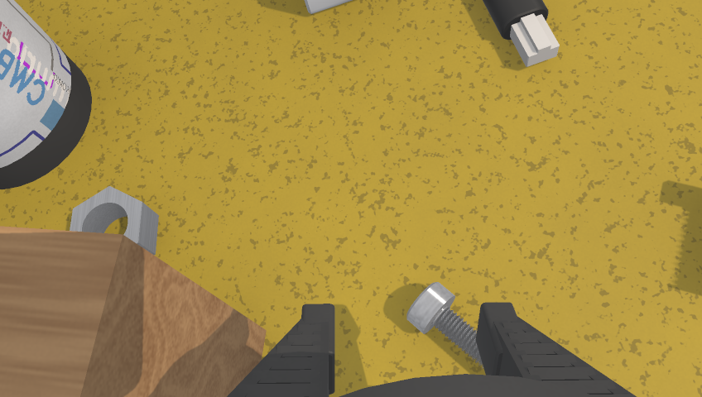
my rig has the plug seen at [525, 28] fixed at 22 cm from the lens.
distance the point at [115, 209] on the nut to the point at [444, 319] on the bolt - 12 cm
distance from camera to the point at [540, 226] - 20 cm
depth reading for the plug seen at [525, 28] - 22 cm
